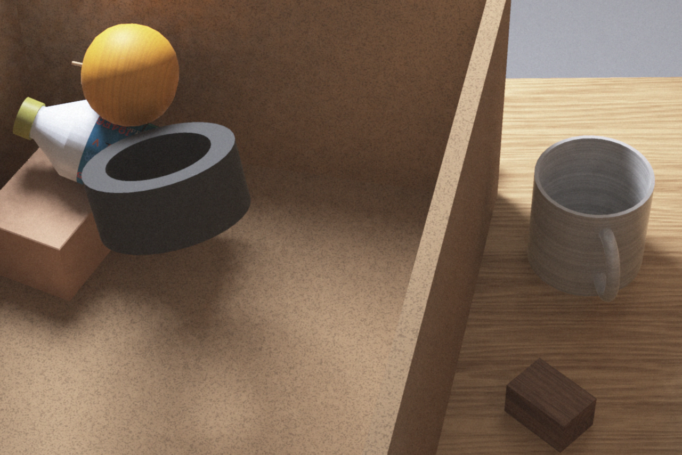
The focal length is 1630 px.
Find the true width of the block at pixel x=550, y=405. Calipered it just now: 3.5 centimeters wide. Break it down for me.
Actual span: about 3.5 cm (as stated)
So the width is 3.5 cm.
